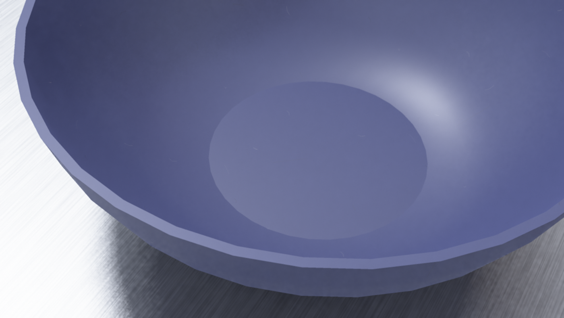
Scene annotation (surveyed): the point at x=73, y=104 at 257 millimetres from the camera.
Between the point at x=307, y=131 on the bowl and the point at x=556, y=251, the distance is 88 millimetres.
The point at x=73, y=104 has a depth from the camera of 257 millimetres.
